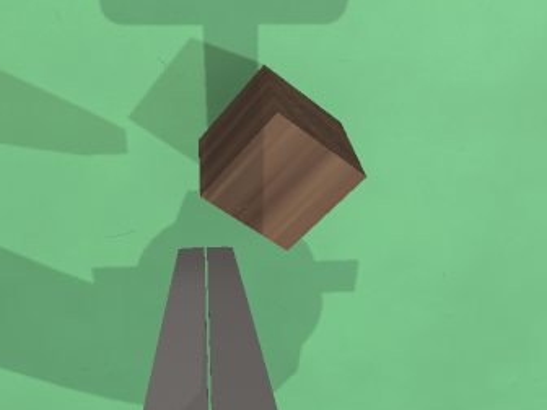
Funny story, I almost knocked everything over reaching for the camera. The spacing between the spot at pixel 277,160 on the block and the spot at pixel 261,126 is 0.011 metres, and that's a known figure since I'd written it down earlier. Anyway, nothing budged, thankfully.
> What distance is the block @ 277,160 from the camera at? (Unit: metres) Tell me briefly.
The depth is 0.164 metres.
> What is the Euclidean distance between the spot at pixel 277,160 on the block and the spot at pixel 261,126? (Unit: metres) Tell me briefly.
Straight line: 0.011 metres.
